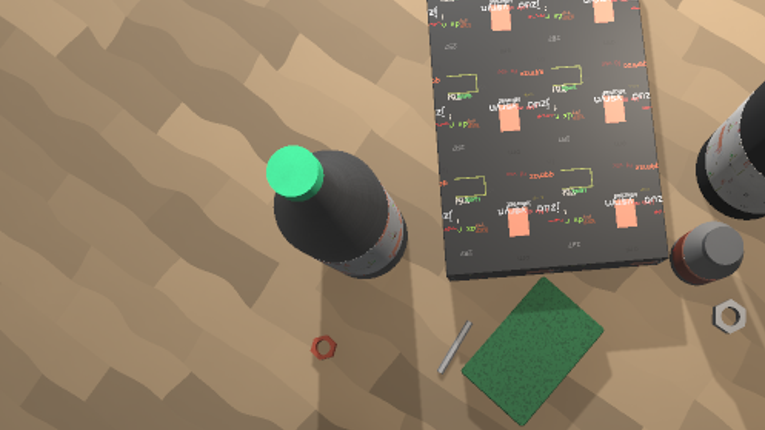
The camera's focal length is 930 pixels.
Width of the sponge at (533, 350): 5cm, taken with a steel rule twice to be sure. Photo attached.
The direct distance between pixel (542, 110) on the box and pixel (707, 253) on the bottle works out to 13cm.
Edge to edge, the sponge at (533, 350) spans 5cm.
